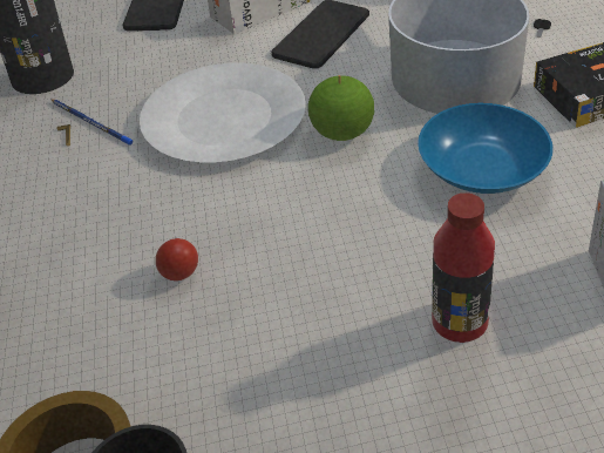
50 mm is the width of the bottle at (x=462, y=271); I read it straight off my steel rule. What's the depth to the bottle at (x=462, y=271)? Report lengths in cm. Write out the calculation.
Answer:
Real span ≈ 5.0 cm (as stated)
Opposite edges: (432, 266), (492, 268)
Span in the image = √((492 − 432)² + (268 − 266)²) = 60 px
Focal length ≈ 860 px
Distance = focal length × real span ÷ span in the image = 860 × 5.0 ÷ 60 = 71.7 cm
